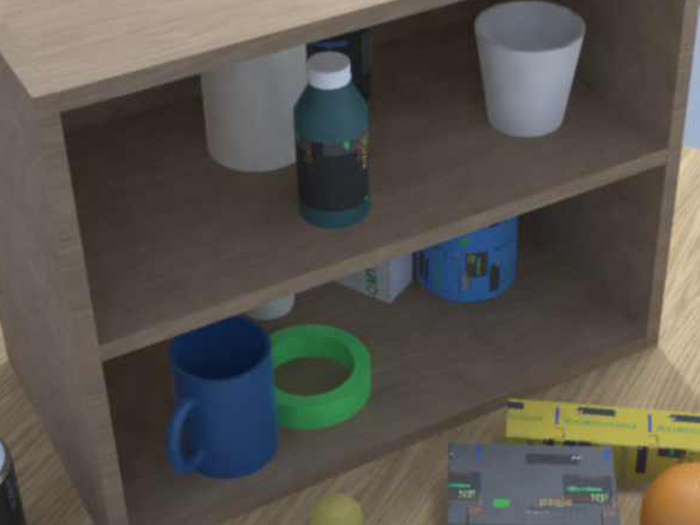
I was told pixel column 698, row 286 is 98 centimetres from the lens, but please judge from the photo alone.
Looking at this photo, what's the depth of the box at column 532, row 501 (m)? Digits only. 1.083
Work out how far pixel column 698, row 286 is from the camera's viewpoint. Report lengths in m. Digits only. 1.334
